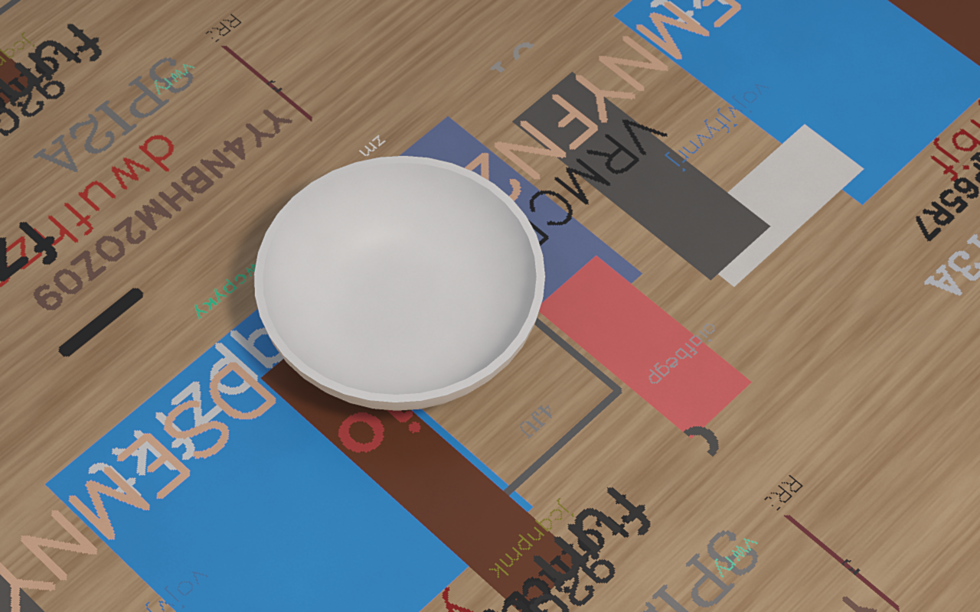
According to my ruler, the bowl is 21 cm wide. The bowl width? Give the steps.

Actual size = 21.0 cm (given)
No estimate is needed, so the answer is 21.0 cm.
